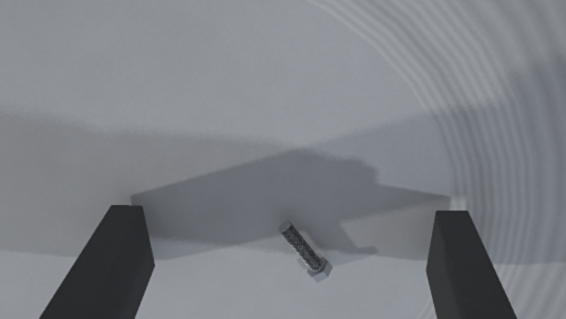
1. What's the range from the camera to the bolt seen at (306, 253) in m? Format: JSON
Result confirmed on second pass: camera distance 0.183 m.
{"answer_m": 0.183}
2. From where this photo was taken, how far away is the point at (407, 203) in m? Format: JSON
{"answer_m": 0.179}
